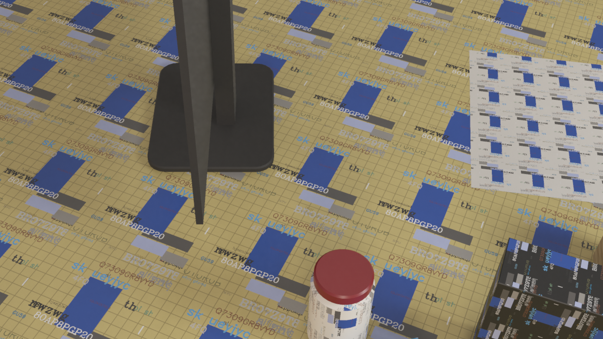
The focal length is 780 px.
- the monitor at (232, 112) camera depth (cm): 106.9
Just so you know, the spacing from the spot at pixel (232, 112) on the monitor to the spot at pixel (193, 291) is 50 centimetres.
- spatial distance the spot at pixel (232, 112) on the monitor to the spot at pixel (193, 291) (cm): 50
